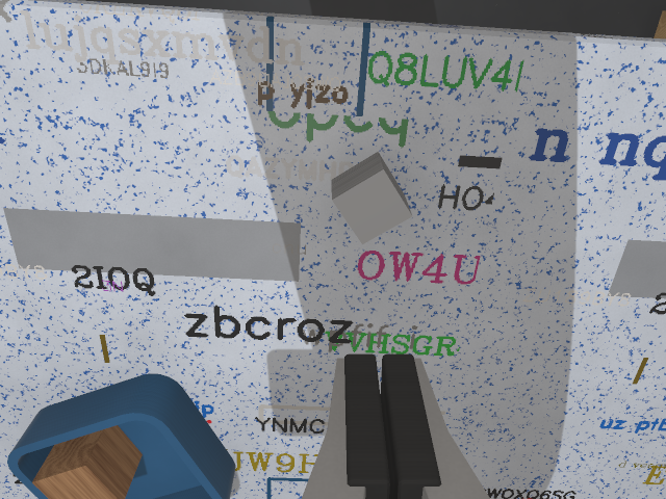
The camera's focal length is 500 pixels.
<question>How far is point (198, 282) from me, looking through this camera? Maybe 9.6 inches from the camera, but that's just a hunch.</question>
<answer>10.7 inches</answer>
